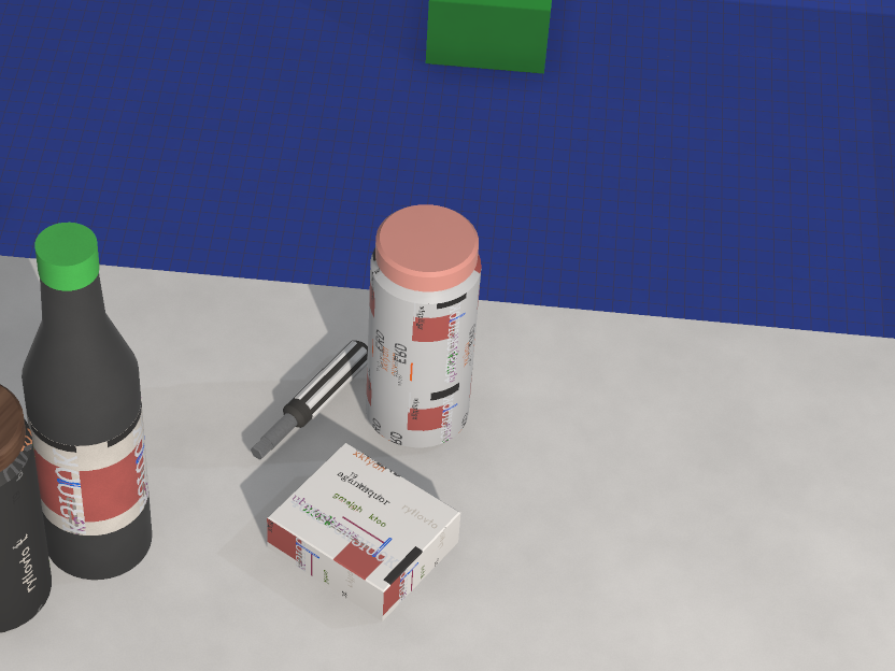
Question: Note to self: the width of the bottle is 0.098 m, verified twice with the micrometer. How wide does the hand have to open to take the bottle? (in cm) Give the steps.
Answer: Actual size = 9.8 cm (as stated)
So the width is 9.8 cm.
